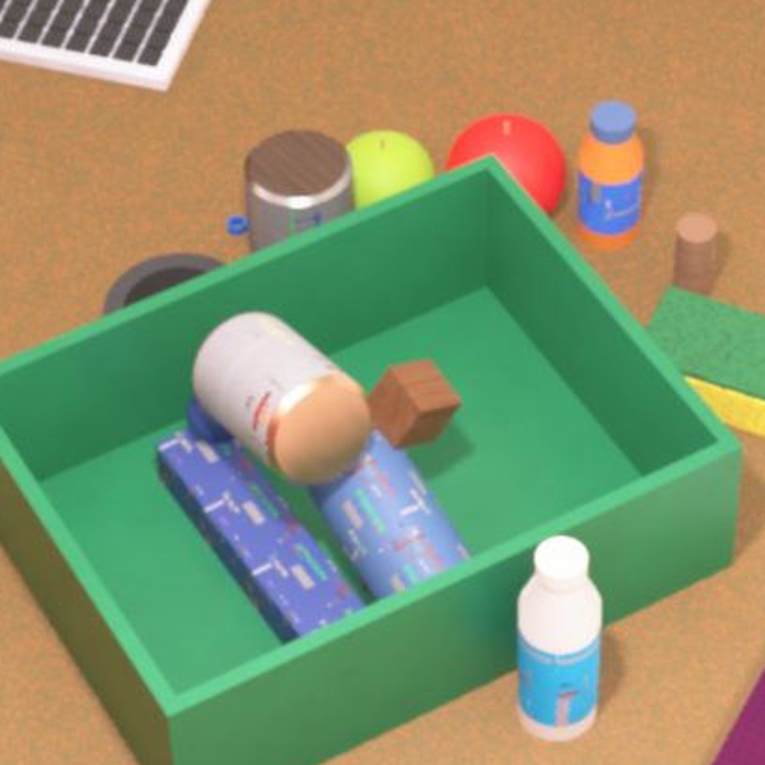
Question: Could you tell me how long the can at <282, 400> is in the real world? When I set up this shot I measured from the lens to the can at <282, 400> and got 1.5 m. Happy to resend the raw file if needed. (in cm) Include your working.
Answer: Distance from the camera ≈ 150.0 cm (your figure)
Edge pixels: (213, 335), (354, 463)
Apparent size = √((354 − 213)² + (463 − 335)²) = 190 px
Focal length ≈ 3240 px
Physical size = distance from the camera × apparent size / focal length = 150.0 × 190 / 3240 = 8.8 cm
